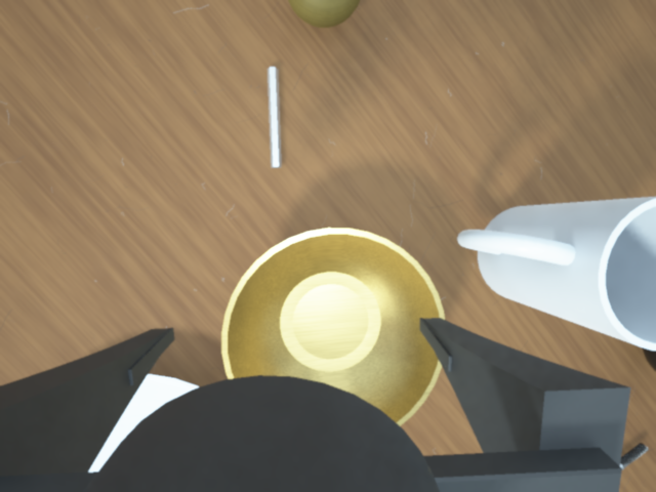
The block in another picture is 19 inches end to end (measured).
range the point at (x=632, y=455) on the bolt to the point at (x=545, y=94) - 10.6 inches
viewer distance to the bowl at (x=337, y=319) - 9.1 inches
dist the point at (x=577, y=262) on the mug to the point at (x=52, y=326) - 11.8 inches
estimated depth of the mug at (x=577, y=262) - 6.1 inches
